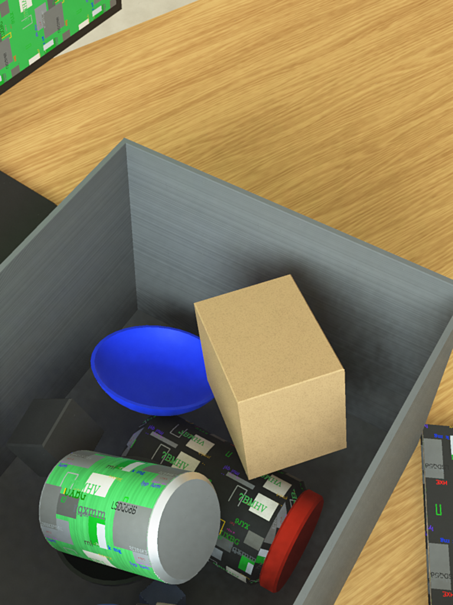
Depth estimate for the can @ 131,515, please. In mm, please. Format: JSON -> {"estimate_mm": 618}
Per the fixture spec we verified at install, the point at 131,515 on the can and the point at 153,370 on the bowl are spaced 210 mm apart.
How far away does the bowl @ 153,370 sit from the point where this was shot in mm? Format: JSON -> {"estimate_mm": 812}
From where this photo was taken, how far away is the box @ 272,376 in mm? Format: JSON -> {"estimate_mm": 651}
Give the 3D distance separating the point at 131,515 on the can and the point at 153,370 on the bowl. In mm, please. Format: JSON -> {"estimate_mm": 210}
